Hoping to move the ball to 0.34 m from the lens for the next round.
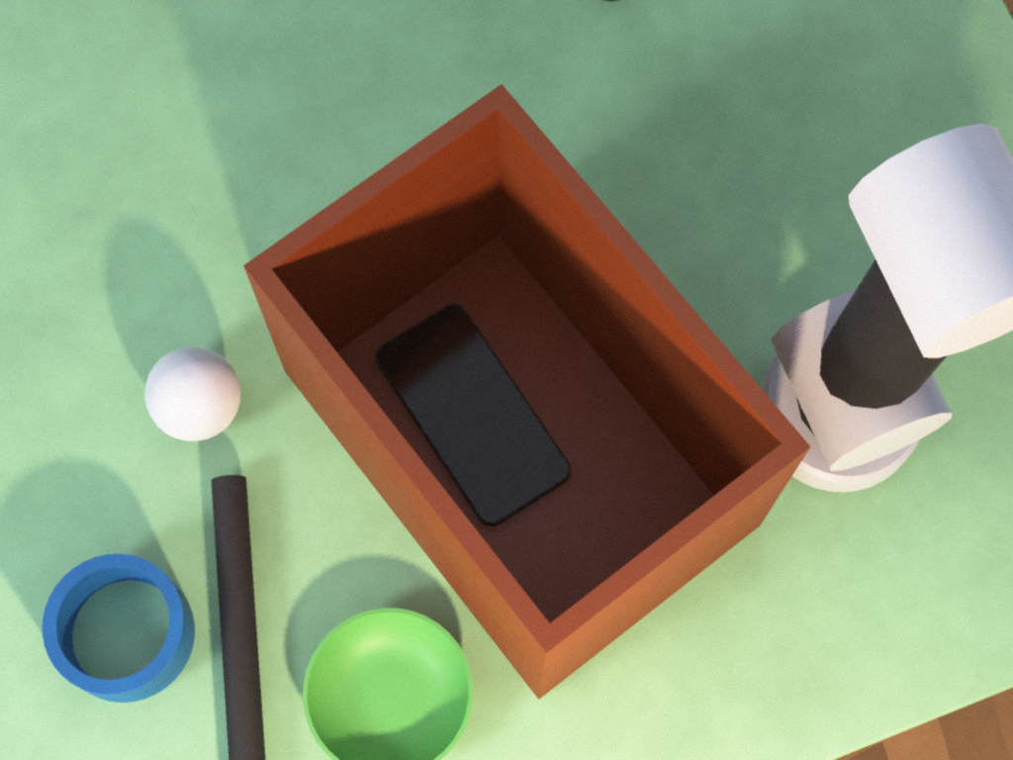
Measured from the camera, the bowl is 1.24 m away.
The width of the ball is 0.06 m.
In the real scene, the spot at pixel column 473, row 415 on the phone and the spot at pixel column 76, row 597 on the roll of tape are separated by 0.3 m, point to point.
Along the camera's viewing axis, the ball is 1.24 m out.
